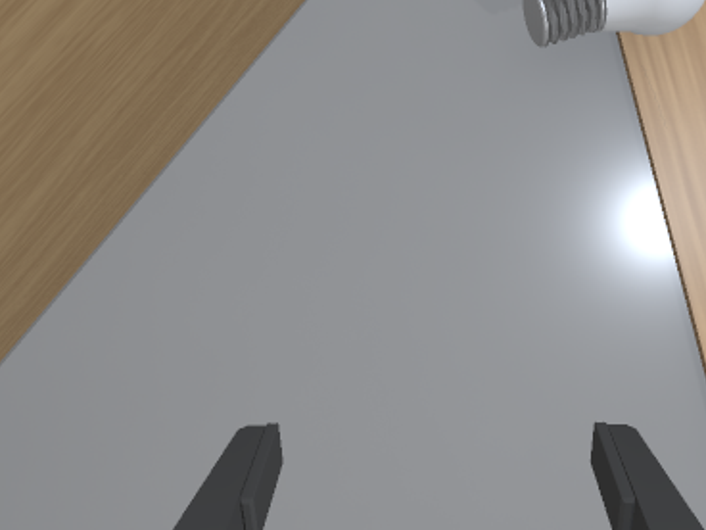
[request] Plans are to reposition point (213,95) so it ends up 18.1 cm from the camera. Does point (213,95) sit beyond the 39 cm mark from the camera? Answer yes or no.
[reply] yes
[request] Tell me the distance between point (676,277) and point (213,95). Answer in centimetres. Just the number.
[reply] 50.8
